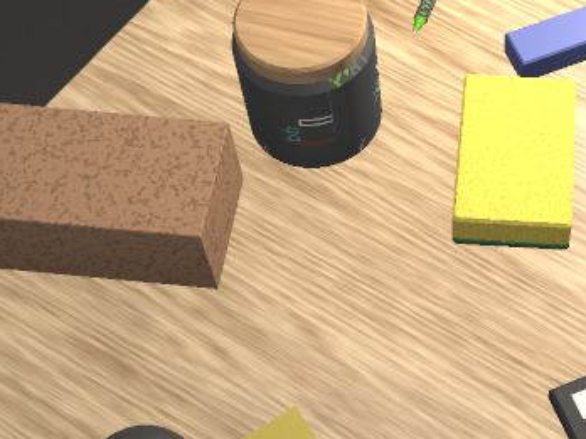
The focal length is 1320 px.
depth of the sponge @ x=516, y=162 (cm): 82.2
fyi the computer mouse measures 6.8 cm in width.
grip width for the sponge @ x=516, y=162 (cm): 7.2
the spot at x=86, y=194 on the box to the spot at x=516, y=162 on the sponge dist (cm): 25.8
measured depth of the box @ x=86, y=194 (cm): 77.1
